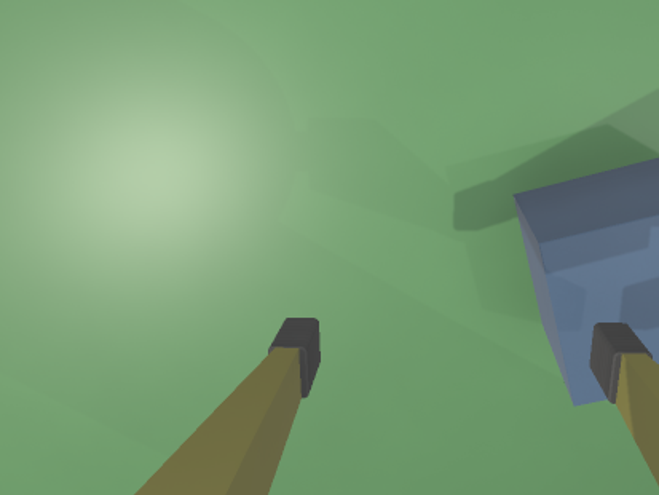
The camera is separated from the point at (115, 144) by 0.242 m.
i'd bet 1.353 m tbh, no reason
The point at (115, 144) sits 0.242 m from the camera.
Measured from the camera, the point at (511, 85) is 0.205 m away.
